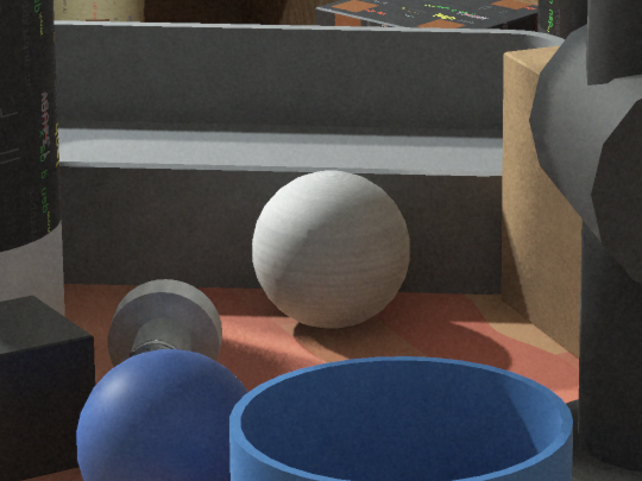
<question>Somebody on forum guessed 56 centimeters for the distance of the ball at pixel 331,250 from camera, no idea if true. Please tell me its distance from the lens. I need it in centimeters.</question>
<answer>108.6</answer>
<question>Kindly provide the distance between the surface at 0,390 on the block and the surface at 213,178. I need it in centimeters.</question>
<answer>19.2</answer>
